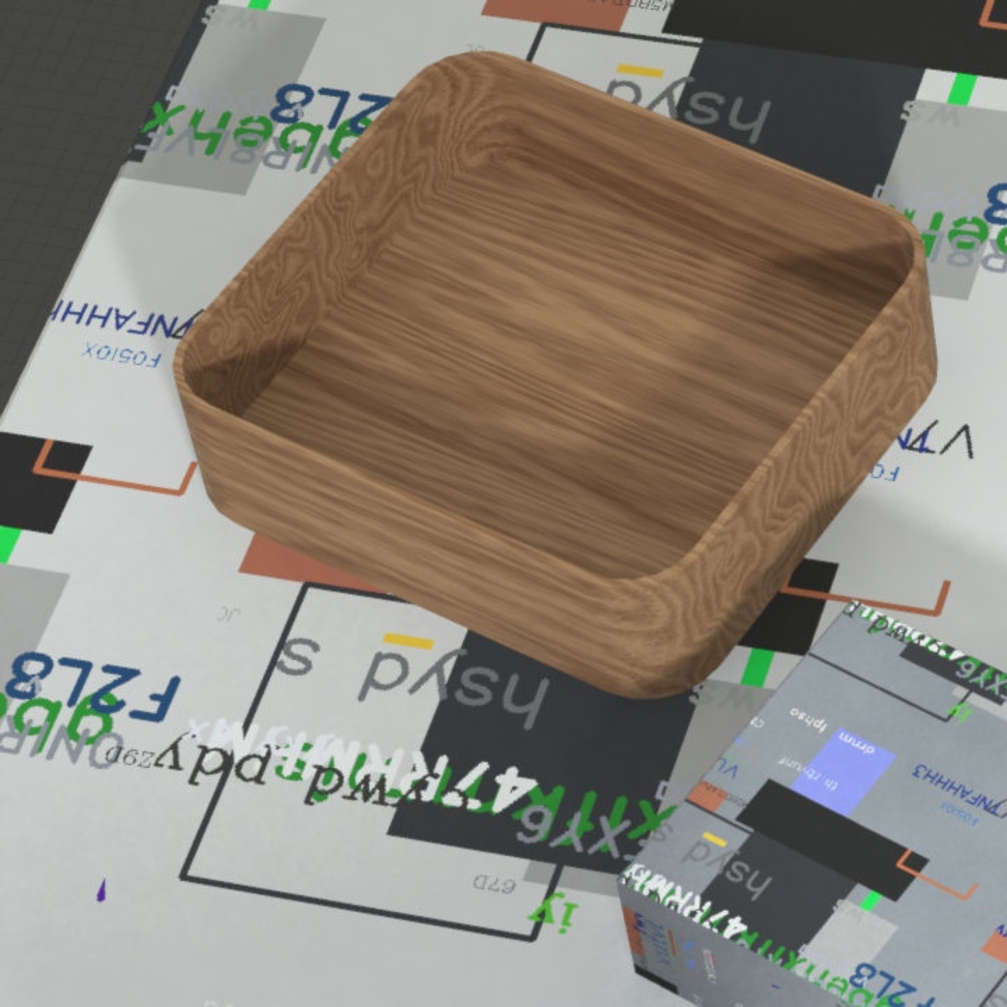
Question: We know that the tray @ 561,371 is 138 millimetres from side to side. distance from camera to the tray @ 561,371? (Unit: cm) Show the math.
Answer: Physical span = 13.8 cm (given)
Edges: (272, 233), (851, 495)
Apparent span = √((851 - 272)² + (495 - 233)²) = 636 px
Focal length ≈ 5340 px
Distance = focal length × physical span / apparent span = 5340 × 13.8 / 636 = 115.9 cm
